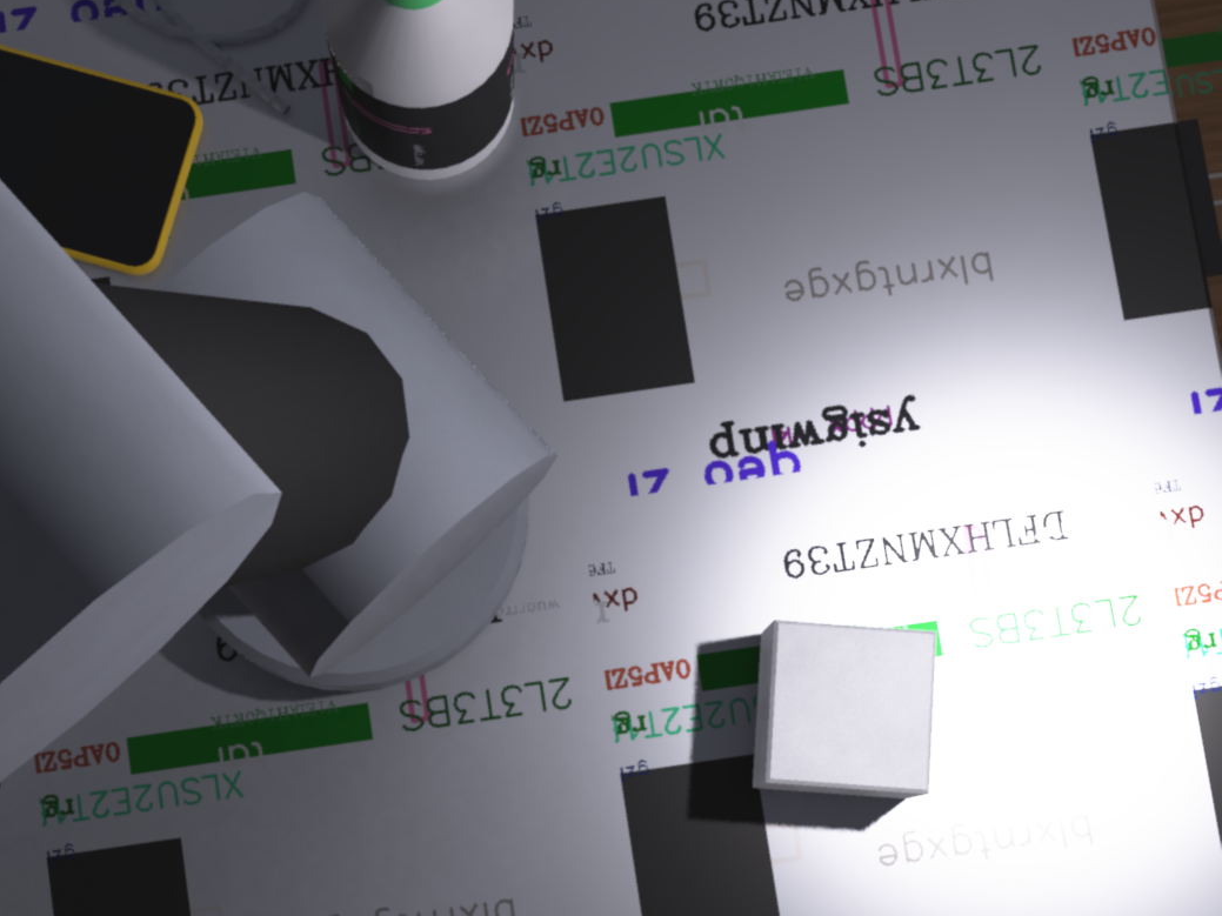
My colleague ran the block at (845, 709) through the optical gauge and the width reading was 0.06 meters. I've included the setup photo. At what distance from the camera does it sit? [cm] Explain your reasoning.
Actual span = 6.0 cm, as given
Endpoints: (758, 704), (933, 714)
Span in the image = sqrt((933 - 758)^2 + (714 - 704)^2) = 175 px
Focal length: about 2820 px
Distance from the camera = focal length * actual span / span in the image = 2820 * 6.0 / 175 = 96.7 cm
